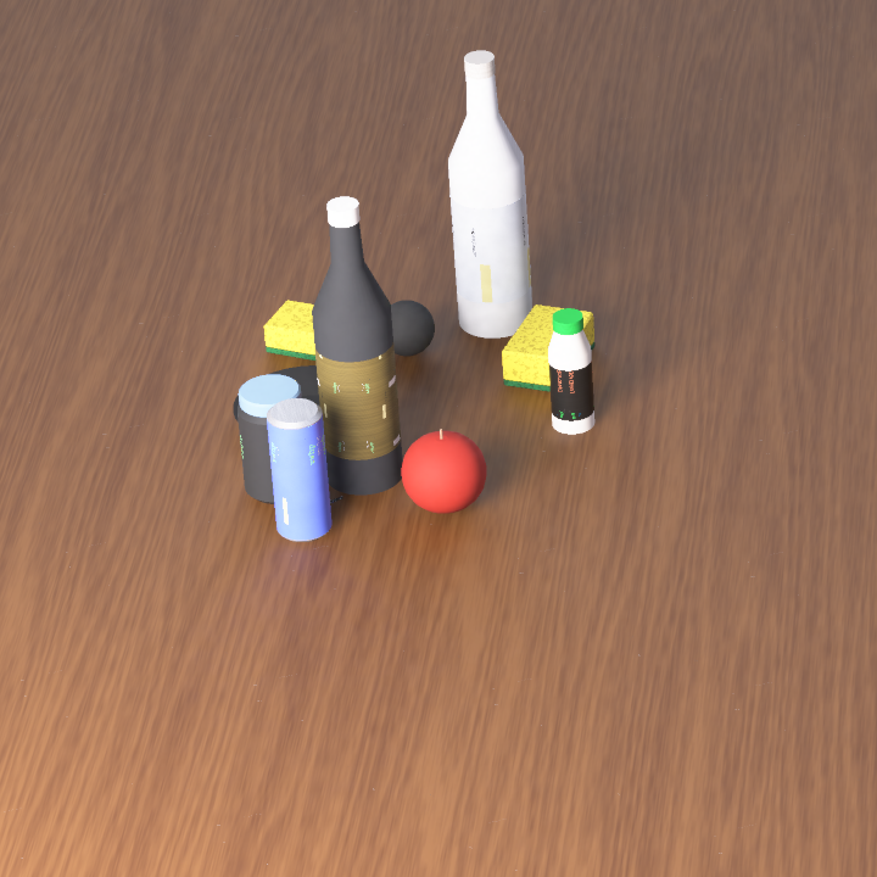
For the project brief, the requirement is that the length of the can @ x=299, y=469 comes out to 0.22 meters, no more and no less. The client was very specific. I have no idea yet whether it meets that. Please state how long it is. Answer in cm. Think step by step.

Depth ~ 471.4 cm
Endpoints: (292, 398), (305, 541)
Apparent size = sqrt((305 - 292)**2 + (541 - 398)**2) = 144 px
Focal length ~ 4960 px
Actual size = depth * apparent size / focal length = 471.4 * 144 / 4960 = 13.7 cm
